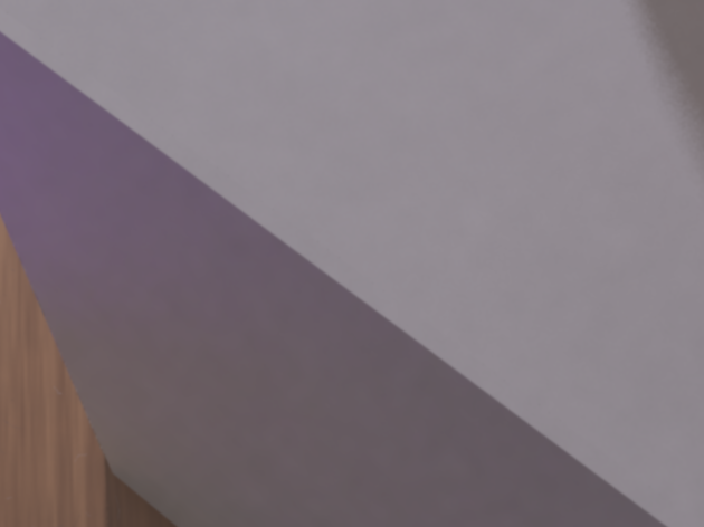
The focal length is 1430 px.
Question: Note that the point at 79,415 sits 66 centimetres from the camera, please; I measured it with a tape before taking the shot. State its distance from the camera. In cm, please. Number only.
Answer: 66

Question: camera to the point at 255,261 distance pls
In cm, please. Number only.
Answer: 28.5

